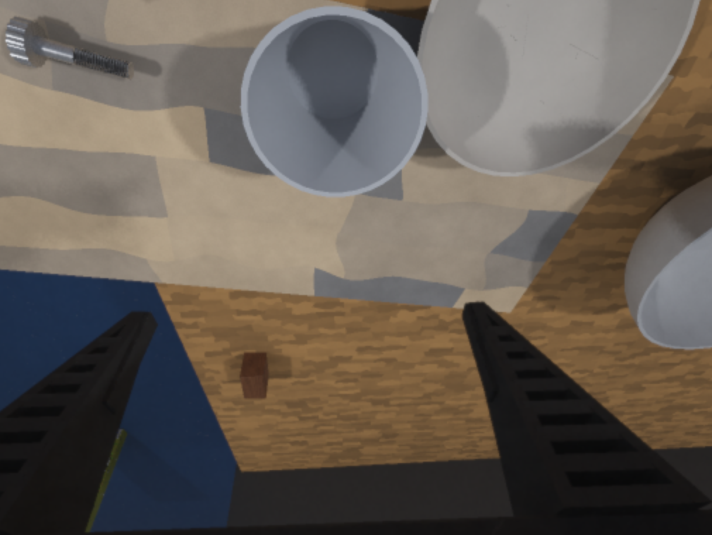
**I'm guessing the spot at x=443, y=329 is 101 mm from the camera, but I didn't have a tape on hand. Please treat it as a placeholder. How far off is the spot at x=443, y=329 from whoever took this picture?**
roughly 439 mm

